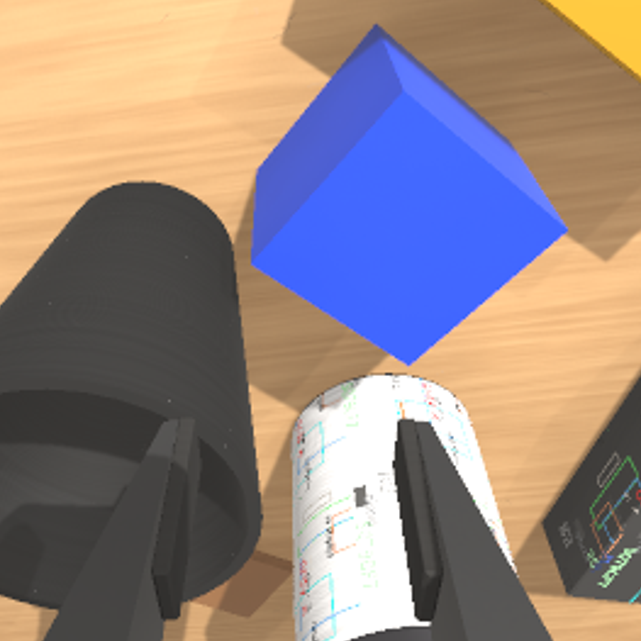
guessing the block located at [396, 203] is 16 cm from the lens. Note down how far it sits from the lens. 16.5 cm
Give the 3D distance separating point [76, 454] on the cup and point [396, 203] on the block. 11.7 cm
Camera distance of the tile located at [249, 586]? 34.6 cm
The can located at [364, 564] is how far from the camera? 20.3 cm
